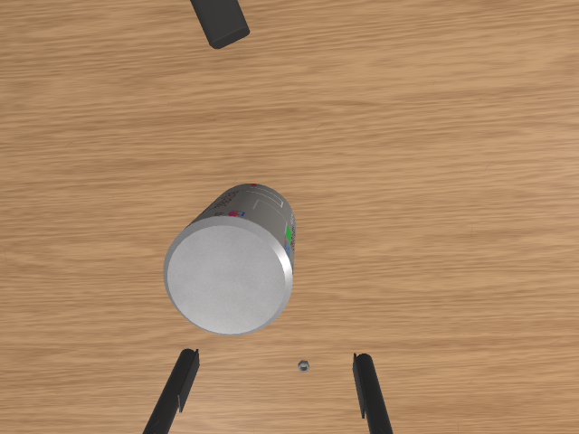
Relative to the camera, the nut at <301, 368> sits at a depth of 33.6 centimeters.
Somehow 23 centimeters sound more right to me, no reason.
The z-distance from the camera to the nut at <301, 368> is 33.6 centimeters.
